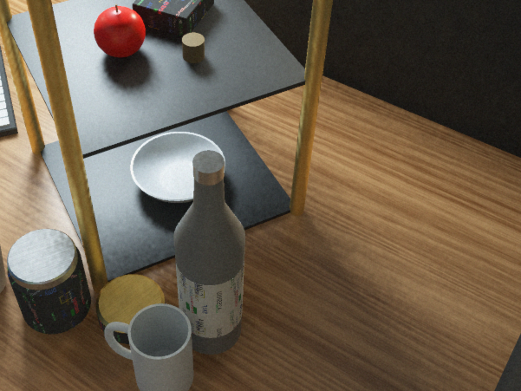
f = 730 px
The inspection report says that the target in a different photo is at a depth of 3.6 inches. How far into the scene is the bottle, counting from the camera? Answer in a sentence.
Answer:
Seen from the camera, the bottle lies at a depth of 29.1 inches.
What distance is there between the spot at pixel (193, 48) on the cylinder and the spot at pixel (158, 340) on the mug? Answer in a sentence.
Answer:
The spot at pixel (193, 48) on the cylinder and the spot at pixel (158, 340) on the mug are 13.7 inches apart.
